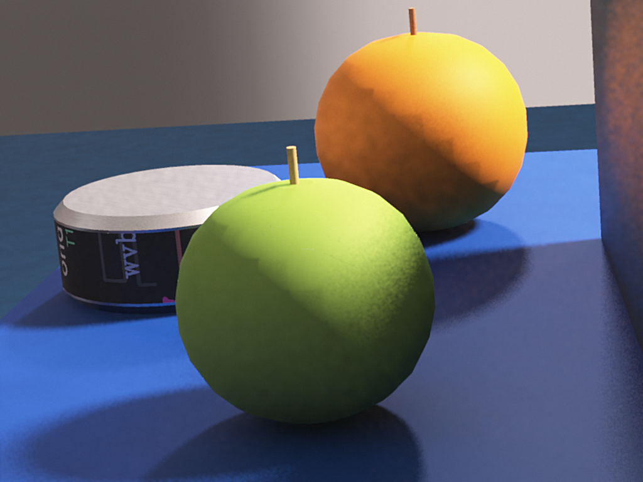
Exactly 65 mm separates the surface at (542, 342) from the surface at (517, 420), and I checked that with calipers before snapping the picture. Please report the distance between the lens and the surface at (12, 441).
483 mm
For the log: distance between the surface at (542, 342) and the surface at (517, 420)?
65 mm
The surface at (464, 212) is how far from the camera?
647 mm
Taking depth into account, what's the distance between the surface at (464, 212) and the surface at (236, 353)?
216 mm
